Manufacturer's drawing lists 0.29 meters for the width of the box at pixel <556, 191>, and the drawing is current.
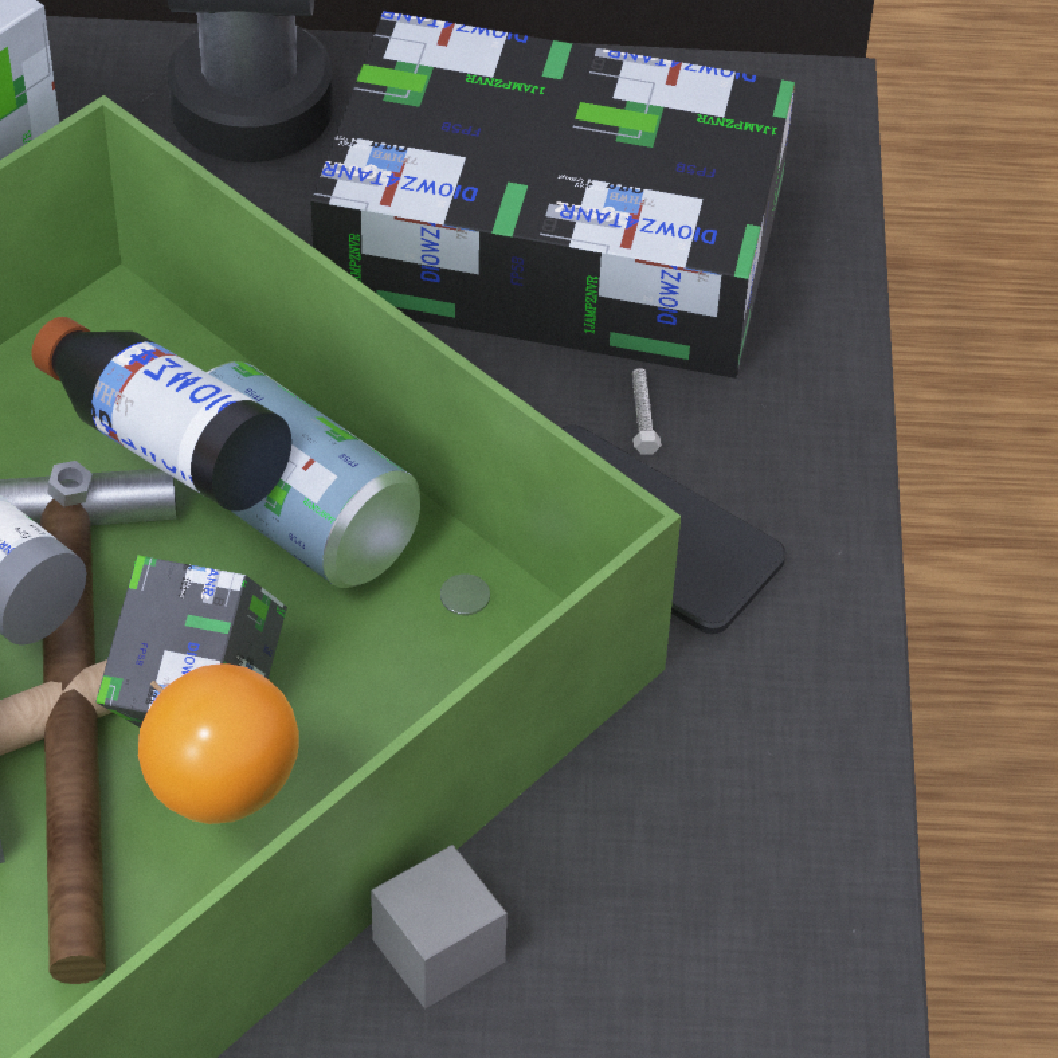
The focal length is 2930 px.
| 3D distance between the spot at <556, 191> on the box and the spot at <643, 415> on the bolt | 0.16 meters. |
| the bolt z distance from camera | 1.89 meters. |
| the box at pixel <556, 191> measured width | 0.29 meters. |
